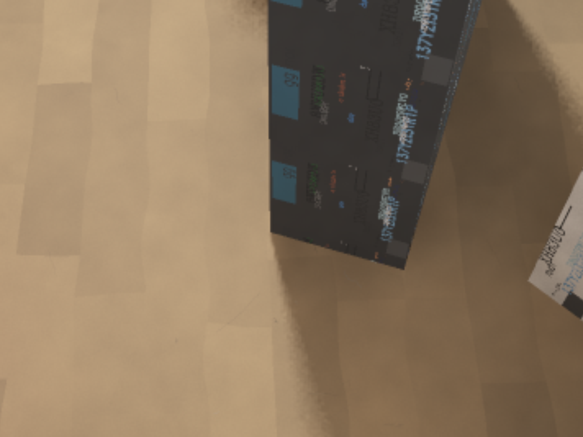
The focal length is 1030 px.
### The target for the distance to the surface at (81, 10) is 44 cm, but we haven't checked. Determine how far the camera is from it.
approx. 53.1 cm

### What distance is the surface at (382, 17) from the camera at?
approx. 32.1 cm

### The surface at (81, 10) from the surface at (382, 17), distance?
approx. 25.5 cm

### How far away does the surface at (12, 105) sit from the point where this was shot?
approx. 50.2 cm

